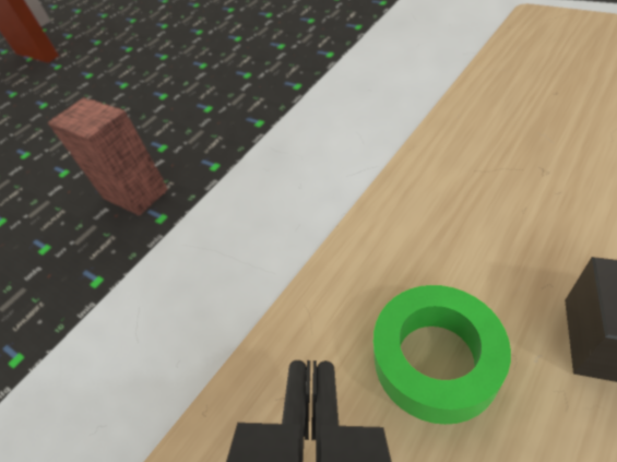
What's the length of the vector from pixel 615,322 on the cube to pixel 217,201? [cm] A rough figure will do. About 21 cm, straight-line.
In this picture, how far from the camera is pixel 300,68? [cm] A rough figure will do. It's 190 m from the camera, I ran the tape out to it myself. Roughly 190 cm. The 190 m figure must have the wrong number or unit.
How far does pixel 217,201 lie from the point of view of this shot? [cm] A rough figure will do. Its depth is about 27 cm.
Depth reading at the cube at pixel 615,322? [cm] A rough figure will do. About 15 cm.
